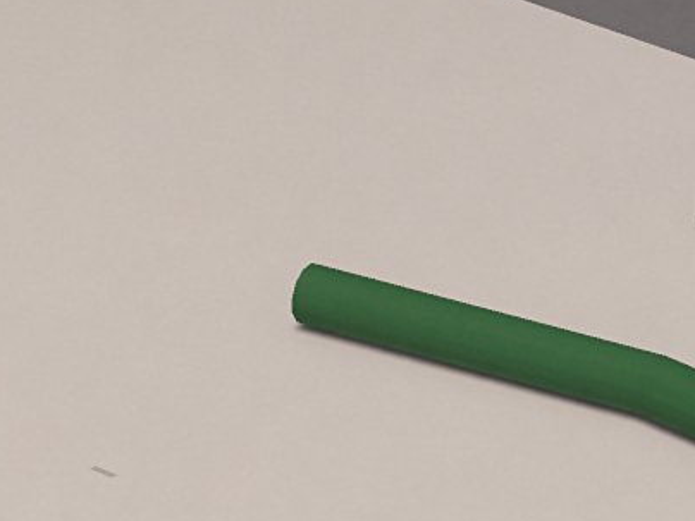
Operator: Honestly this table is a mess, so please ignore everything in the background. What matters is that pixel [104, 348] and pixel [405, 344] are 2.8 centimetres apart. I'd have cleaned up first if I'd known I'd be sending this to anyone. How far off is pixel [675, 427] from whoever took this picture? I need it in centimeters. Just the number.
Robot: 61.9
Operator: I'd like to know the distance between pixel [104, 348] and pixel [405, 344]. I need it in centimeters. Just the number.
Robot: 2.8
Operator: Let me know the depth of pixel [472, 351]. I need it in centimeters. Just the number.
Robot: 62.8
